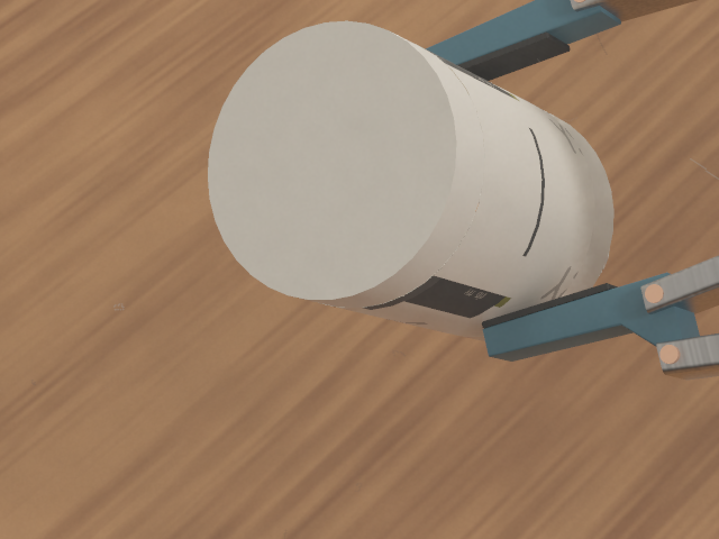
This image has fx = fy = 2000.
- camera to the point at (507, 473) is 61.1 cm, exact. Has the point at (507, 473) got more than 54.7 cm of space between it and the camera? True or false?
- True
